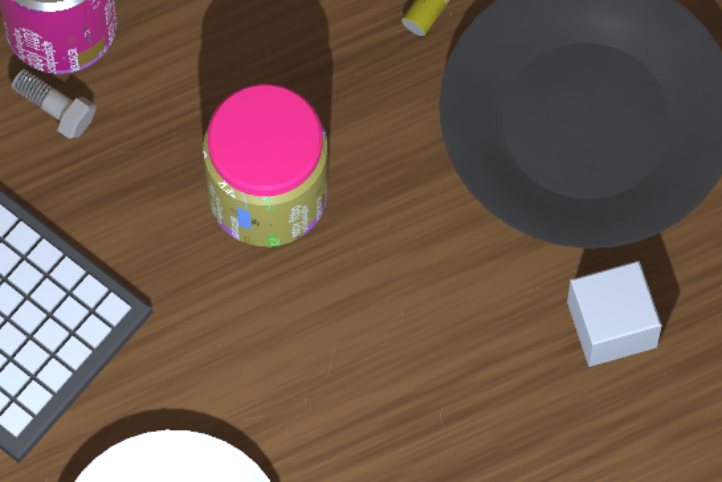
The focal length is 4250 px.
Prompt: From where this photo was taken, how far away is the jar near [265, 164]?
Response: 2.63 m

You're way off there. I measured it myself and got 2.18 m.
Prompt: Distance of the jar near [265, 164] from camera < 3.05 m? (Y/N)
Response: Y

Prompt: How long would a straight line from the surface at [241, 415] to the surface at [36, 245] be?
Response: 0.14 m

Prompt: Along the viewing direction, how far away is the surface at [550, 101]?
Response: 2.28 m

